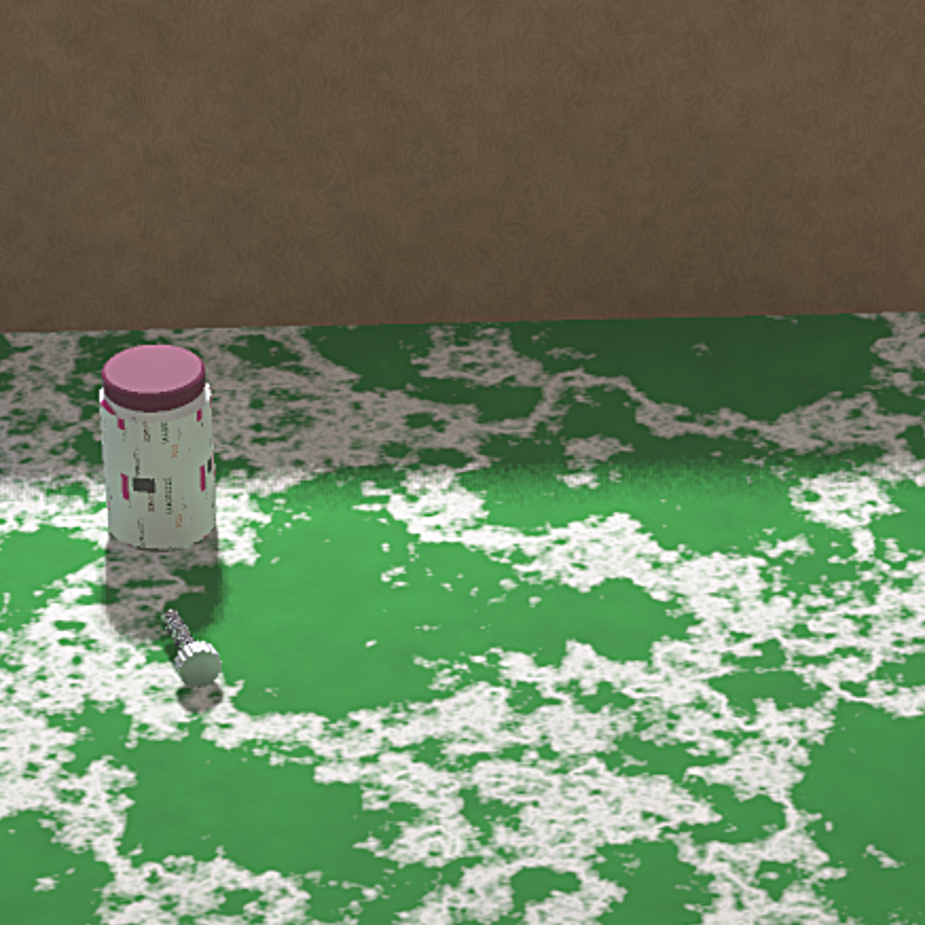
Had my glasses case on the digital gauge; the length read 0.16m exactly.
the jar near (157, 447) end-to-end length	0.14m
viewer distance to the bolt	2.75m
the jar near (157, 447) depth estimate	2.85m
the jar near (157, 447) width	0.07m
